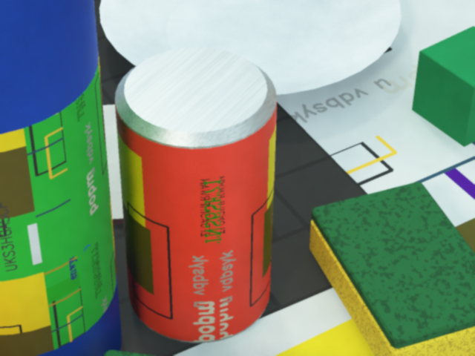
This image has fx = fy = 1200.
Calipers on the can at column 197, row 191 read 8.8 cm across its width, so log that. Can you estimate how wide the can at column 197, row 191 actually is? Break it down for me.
Real size ≈ 8.8 cm (as stated)
No estimate is needed, so the answer is 8.8 cm.
